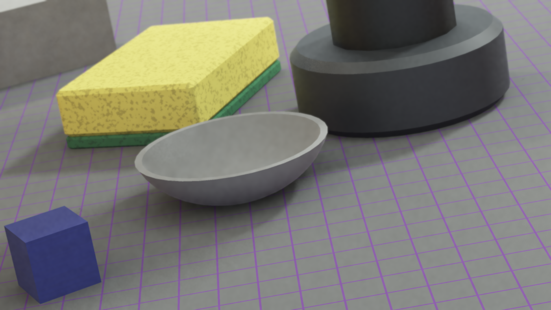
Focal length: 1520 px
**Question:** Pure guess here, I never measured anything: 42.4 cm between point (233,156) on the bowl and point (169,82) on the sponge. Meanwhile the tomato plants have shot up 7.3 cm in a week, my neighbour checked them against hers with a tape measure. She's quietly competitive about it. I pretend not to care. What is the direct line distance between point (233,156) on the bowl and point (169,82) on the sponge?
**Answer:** 6.3 cm

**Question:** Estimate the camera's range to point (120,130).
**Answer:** 71.3 cm

